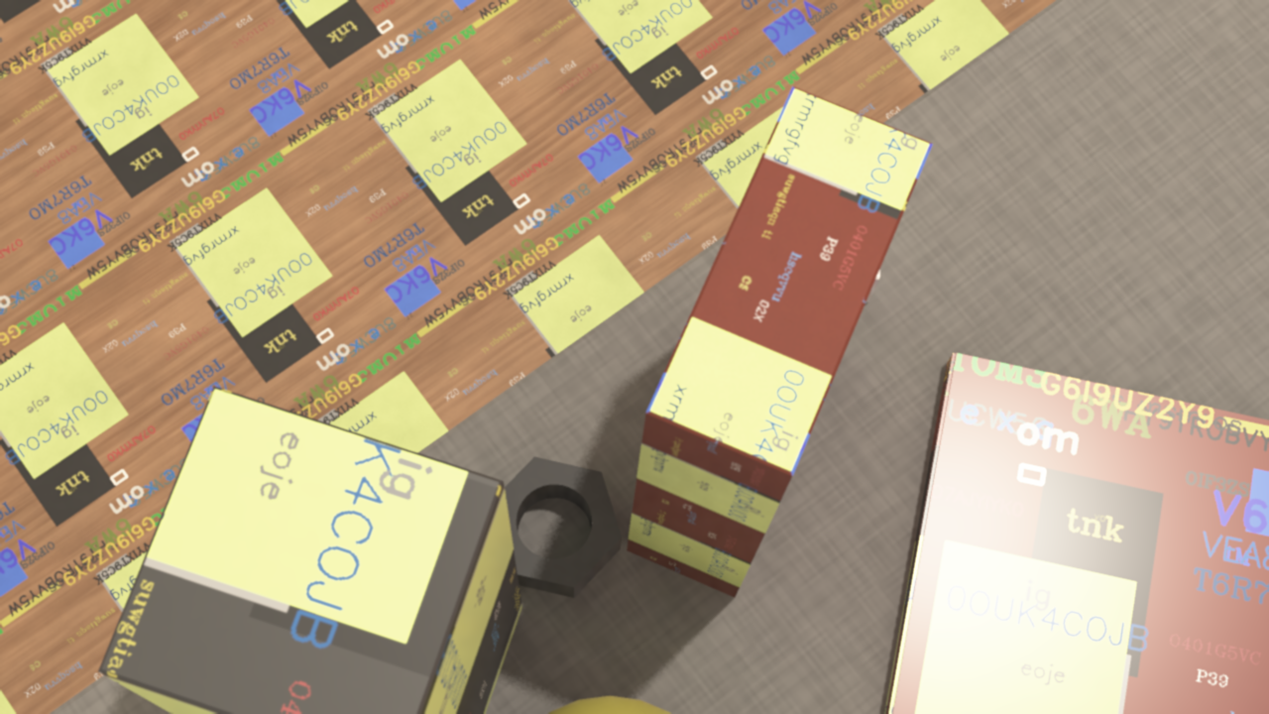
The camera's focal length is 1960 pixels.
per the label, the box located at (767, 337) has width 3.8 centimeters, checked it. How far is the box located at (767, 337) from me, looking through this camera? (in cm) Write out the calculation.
Physical size: about 3.8 cm (as stated)
Endpoints: (693, 309), (836, 372)
Size in the image = sqrt((836 - 693)^2 + (372 - 309)^2) = 156 px
Distance from the camera = focal length * physical size / size in the image = 1960 * 3.8 / 156 = 47.7 cm
